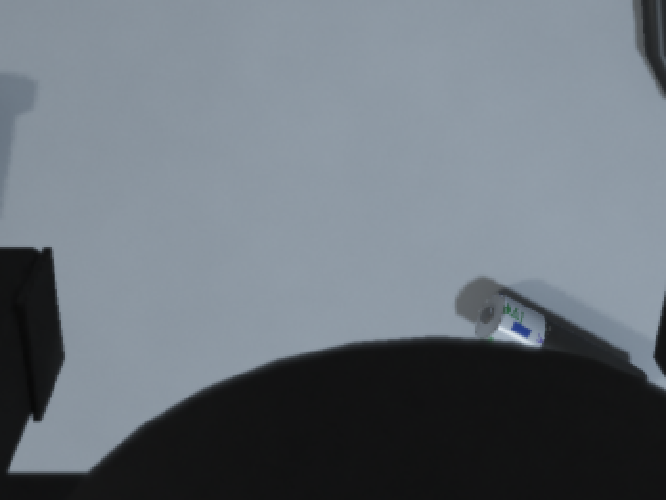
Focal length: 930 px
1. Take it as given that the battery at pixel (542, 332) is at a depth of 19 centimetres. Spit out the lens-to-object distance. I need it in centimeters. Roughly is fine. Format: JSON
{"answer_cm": 19}
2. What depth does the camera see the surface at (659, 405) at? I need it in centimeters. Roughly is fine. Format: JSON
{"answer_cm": 5}
